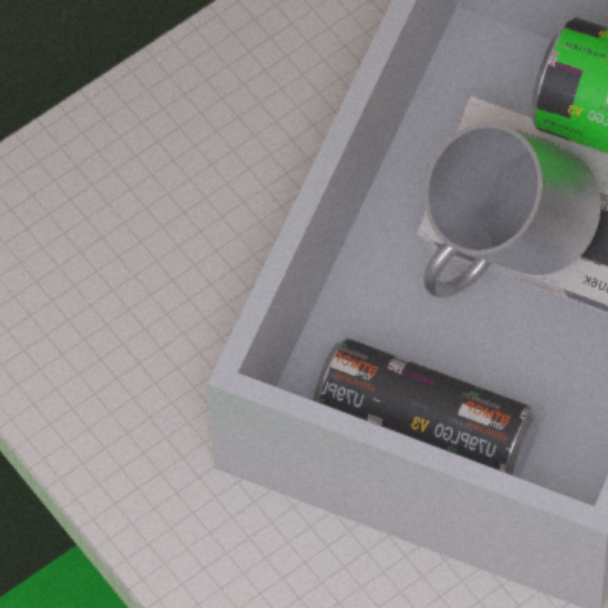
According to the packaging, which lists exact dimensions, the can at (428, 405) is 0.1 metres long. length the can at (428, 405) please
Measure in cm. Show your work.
Real size = 10.0 cm (your figure)
There's nothing to calculate: the length is 10.0 cm.
